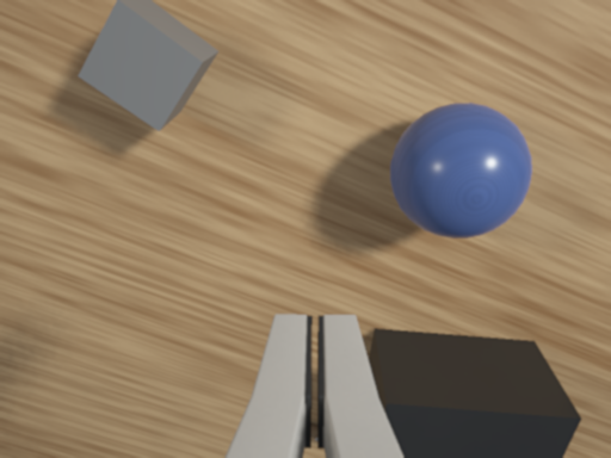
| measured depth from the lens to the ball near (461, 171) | 0.176 m |
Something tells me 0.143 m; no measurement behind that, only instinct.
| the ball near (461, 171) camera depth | 0.176 m |
